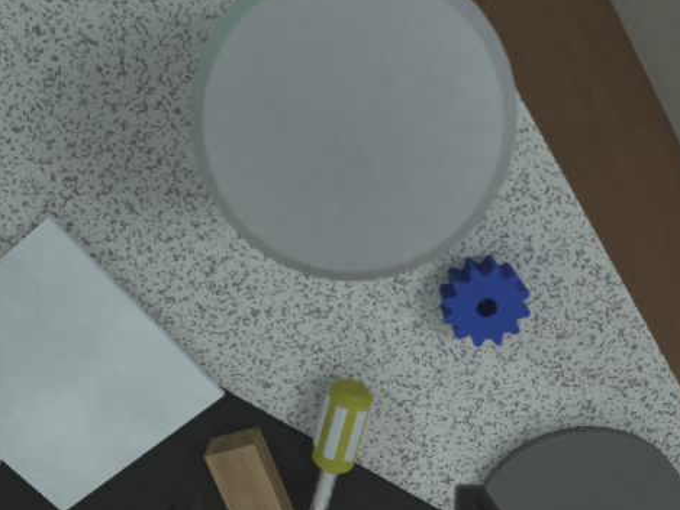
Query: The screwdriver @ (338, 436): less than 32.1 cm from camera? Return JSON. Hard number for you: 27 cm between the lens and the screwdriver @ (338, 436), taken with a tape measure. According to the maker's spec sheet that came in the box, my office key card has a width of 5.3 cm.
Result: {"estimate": true}
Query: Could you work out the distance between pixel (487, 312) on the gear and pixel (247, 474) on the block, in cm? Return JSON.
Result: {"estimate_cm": 13.2}
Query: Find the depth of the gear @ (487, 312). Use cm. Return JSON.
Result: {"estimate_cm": 26.2}
